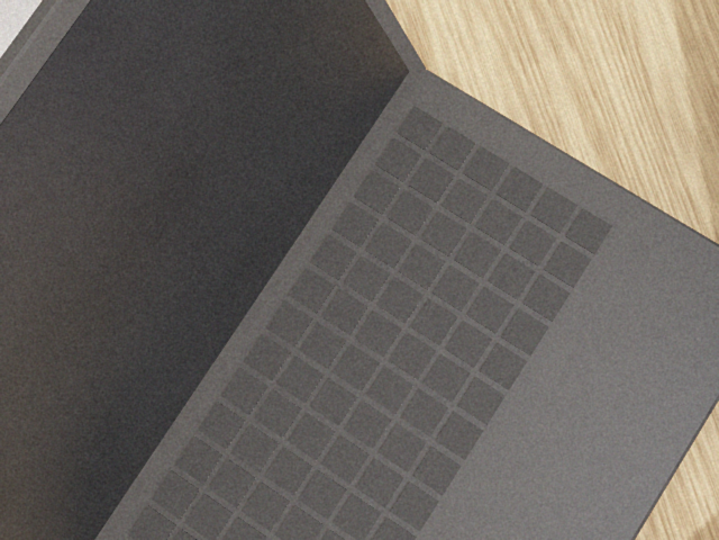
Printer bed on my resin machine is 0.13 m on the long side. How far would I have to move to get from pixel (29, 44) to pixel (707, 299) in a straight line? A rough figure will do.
about 0.31 m
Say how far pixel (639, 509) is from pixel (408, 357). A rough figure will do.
about 0.12 m
